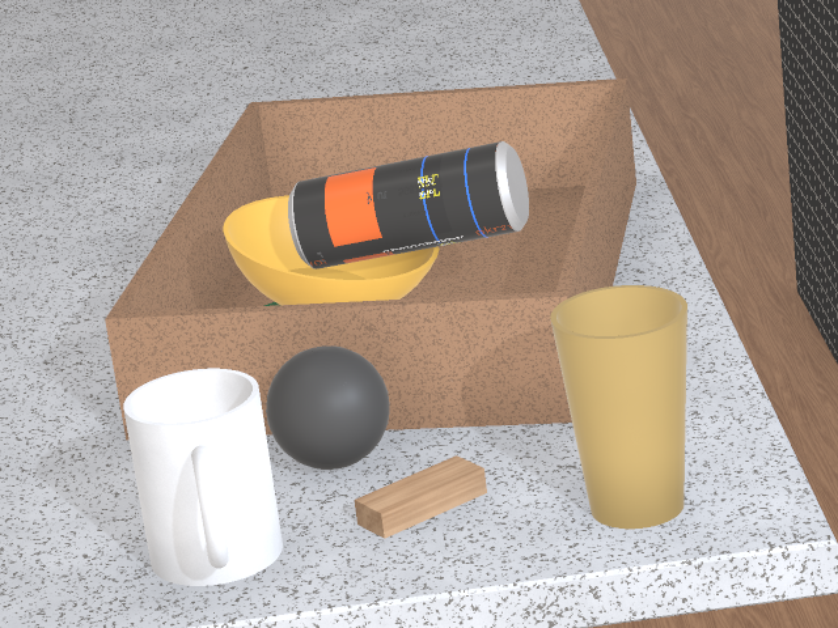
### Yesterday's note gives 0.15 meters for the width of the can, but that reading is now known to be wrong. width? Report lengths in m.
~0.05 meters

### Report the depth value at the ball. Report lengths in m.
~1.39 meters

